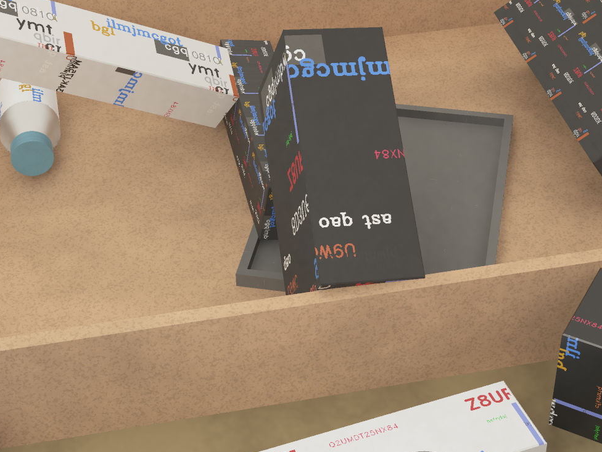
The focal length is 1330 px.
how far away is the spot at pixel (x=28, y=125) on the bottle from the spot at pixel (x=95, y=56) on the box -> roughly 3.6 inches
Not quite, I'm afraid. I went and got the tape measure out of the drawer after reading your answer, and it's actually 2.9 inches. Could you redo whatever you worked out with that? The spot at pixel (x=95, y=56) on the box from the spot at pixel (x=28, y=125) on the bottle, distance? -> The stated value is 2.9 inches.
